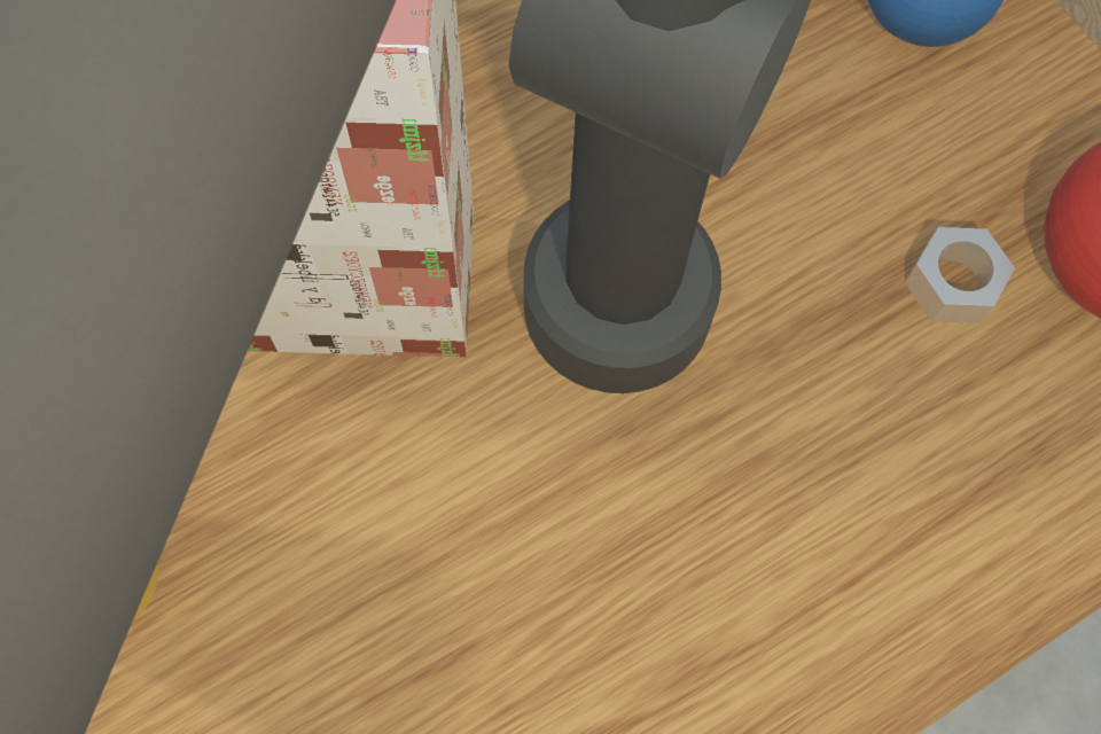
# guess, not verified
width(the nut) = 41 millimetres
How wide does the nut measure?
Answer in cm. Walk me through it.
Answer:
Distance from the camera ≈ 48.1 cm
Edge pixels: (921, 253), (997, 297)
Apparent size = √((997 − 921)² + (297 − 253)²) = 88 px
Focal length ≈ 1280 px
Real size = distance from the camera × apparent size ÷ focal length = 48.1 × 88 ÷ 1280 = 3.3 cm
